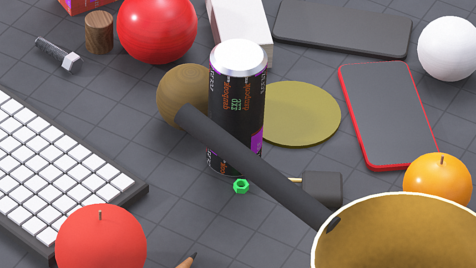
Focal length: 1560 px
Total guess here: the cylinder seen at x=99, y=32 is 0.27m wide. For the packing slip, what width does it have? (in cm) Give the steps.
Depth ≈ 161.3 cm
Edges: (85, 32), (112, 32)
Apparent size = 112 − 85 = 27 px
True size = depth × apparent size / focal length = 161.3 × 27 / 1560 = 2.8 cm
